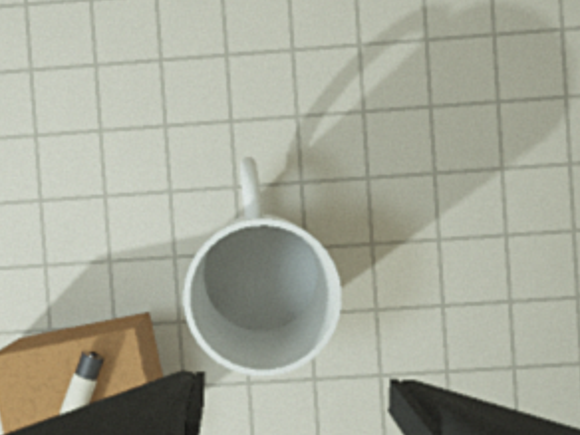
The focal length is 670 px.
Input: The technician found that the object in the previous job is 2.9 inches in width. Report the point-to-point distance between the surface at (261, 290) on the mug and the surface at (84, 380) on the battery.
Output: Approximately 5.3 inches.
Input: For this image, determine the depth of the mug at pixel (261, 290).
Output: Approximately 18.3 inches.
